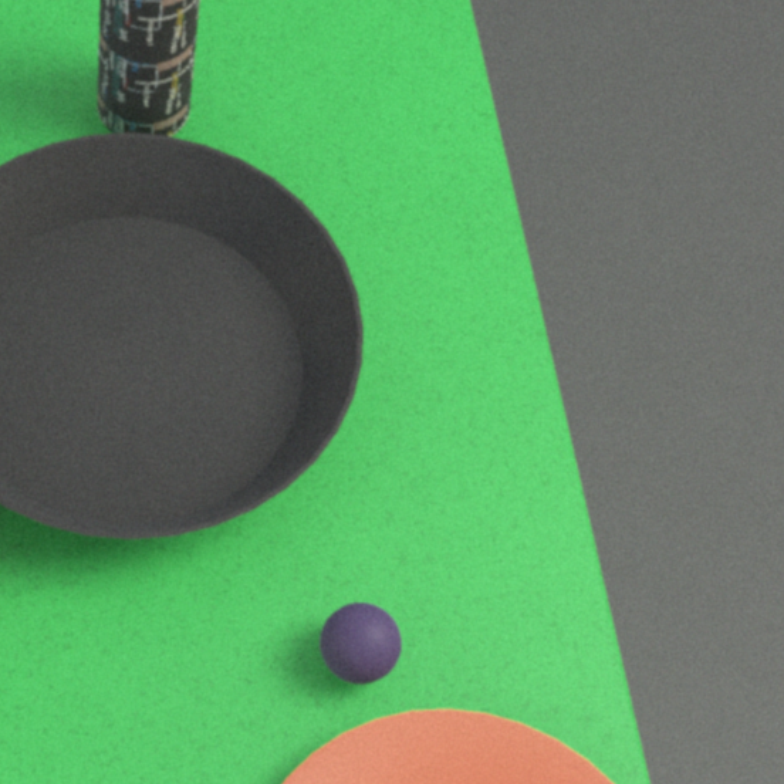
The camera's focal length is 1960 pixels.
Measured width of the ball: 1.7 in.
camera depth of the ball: 41.3 in.
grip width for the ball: 1.7 in.
